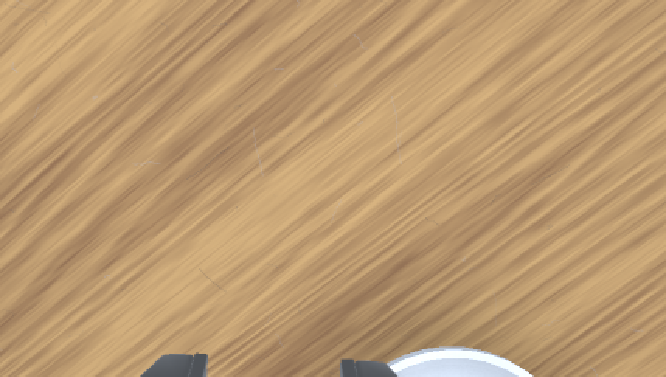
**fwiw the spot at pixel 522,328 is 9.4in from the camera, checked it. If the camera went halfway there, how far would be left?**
4.7in

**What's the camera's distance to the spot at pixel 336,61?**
Approx. 8.6in

